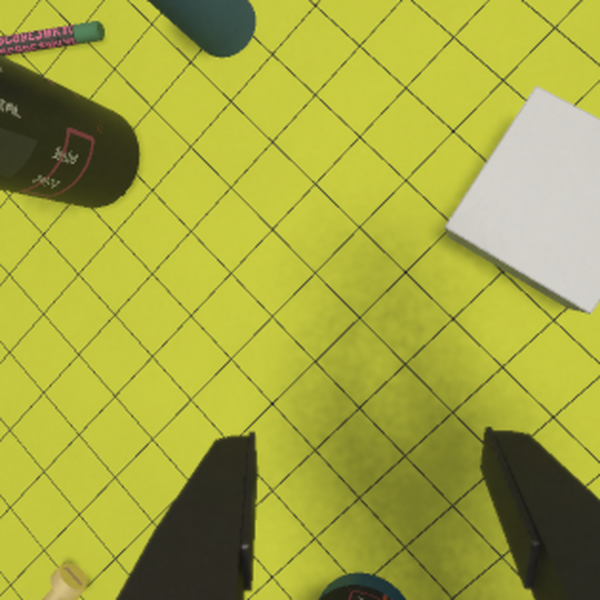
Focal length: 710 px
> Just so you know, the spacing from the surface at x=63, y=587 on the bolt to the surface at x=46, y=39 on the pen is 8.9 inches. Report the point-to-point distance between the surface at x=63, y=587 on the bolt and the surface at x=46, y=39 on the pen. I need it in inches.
8.9 inches
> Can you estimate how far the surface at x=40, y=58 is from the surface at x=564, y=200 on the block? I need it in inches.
Around 8.7 inches
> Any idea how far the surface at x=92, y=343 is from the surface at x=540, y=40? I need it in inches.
Around 8.2 inches
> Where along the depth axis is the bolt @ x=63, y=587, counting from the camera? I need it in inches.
Around 11.3 inches
